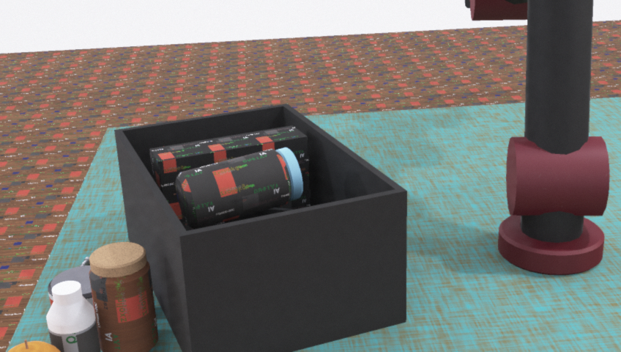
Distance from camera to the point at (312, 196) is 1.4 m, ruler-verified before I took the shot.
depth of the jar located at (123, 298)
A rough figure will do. 1.06 m
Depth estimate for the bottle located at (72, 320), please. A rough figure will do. 1.03 m
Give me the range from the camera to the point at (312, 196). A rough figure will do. 1.4 m
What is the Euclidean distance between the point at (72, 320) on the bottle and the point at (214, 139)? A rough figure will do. 0.39 m
